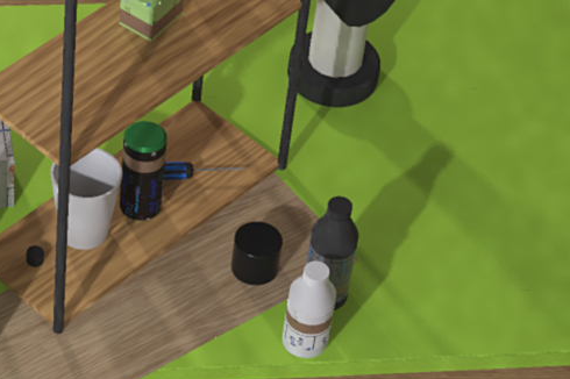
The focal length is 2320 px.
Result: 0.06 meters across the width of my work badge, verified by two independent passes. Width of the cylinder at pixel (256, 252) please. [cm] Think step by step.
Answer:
Distance ≈ 285.5 cm
Opposite edges: (233, 250), (279, 256)
Span in pixels = sqrt((279 - 233)^2 + (256 - 250)^2) = 46 px
Actual span = distance * span in pixels / focal length = 285.5 * 46 / 2320 = 5.7 cm
